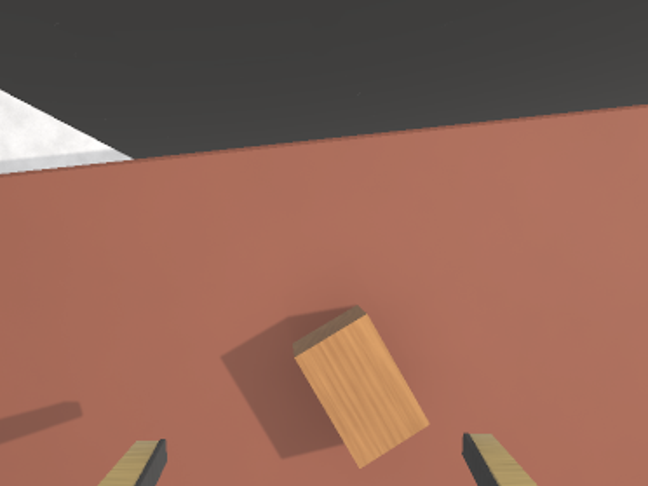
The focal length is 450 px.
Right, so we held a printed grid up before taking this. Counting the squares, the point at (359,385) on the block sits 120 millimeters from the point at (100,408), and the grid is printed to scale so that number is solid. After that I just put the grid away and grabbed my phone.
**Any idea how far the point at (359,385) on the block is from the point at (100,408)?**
120 millimeters

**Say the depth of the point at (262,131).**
about 468 millimeters

